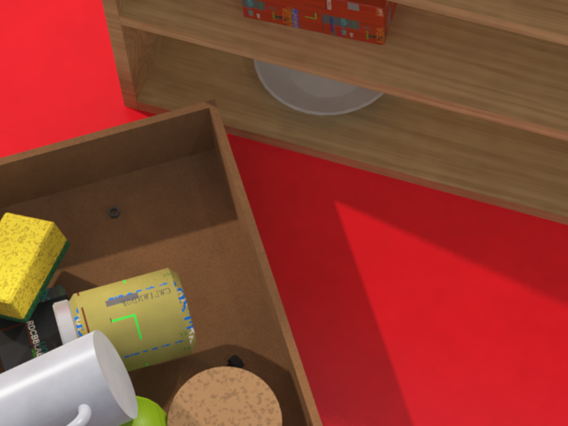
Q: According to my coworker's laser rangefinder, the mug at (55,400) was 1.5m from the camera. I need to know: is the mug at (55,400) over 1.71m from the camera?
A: no
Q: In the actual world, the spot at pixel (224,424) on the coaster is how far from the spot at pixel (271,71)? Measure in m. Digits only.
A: 0.32
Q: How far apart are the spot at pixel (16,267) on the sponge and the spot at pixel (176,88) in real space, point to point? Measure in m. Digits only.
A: 0.22
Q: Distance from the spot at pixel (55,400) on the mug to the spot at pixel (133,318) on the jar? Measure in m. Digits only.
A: 0.1
